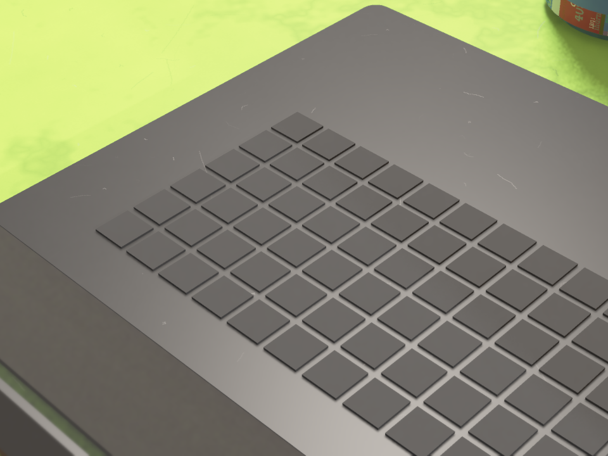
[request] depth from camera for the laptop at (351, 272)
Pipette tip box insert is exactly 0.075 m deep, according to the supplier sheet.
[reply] 0.456 m
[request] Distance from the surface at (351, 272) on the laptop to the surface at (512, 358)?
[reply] 0.07 m
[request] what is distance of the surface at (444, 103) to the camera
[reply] 0.543 m
